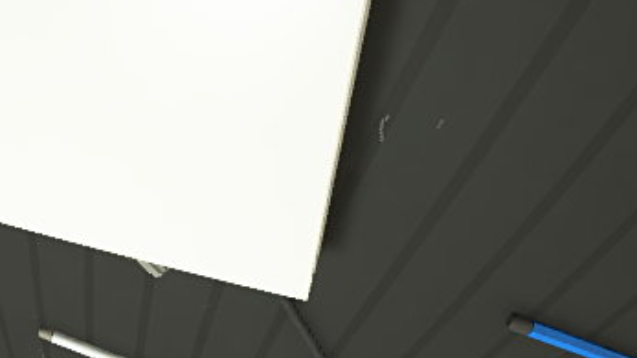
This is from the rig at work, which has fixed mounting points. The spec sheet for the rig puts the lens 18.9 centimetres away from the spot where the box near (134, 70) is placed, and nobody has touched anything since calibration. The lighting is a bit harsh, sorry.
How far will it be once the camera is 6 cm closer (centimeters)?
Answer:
It works out to 12.9 cm.
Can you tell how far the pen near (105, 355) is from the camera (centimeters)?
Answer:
38.6 cm.
